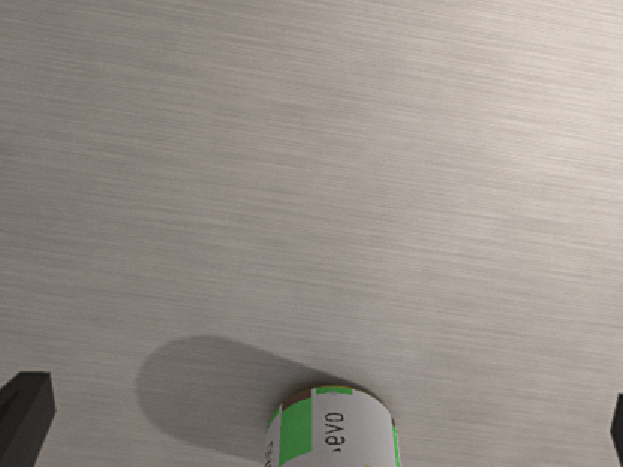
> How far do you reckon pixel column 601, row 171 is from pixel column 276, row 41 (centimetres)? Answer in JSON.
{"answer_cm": 15.1}
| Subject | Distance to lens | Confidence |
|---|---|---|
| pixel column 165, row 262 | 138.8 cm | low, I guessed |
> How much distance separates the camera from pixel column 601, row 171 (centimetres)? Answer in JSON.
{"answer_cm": 37}
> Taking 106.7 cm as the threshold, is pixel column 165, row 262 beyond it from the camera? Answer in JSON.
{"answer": false}
